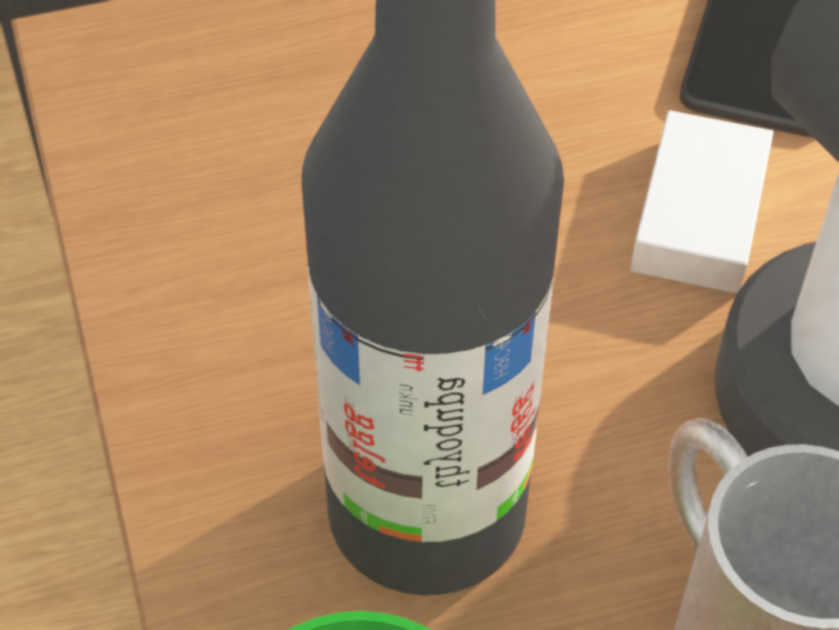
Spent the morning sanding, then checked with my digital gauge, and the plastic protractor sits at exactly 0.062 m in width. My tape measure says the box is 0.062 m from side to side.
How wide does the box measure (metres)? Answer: 0.062 metres
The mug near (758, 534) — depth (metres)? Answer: 0.742 metres
